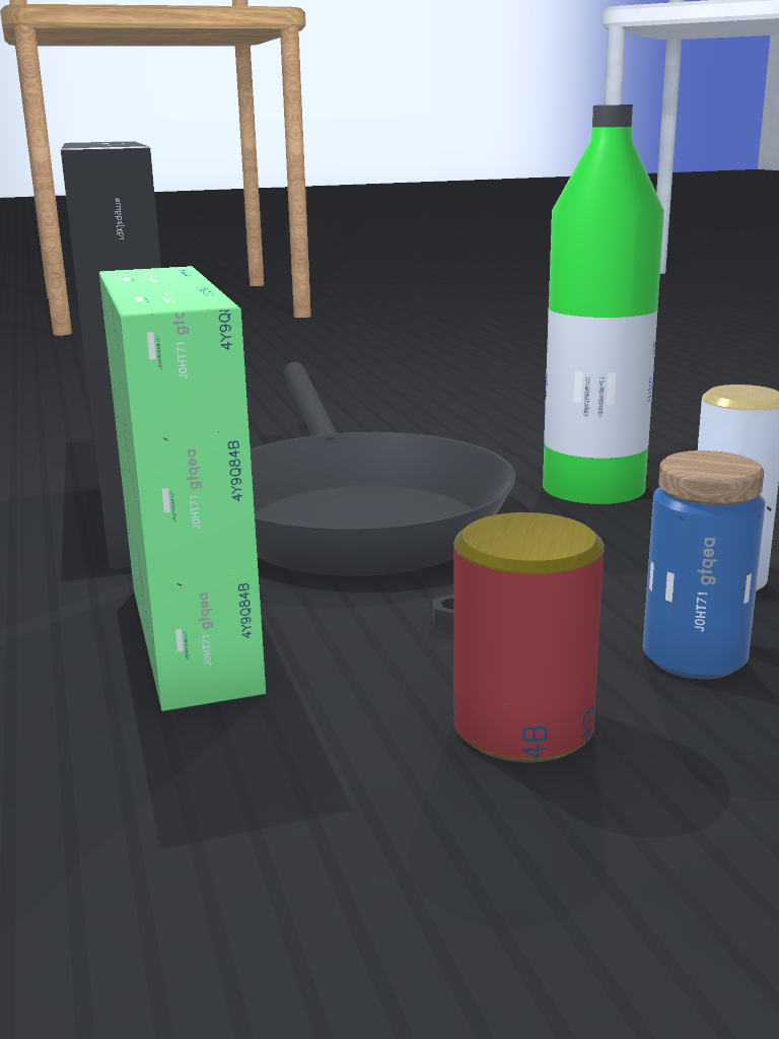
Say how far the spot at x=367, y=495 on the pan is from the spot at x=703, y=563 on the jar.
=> 15.1 inches.
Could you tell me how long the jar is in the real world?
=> 5.1 inches.
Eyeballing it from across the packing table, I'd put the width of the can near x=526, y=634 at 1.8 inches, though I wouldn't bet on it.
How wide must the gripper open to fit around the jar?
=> 2.3 inches.
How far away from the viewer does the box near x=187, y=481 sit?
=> 22.1 inches.
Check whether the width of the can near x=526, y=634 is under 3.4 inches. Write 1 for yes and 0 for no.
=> 1
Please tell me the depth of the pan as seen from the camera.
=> 36.3 inches.
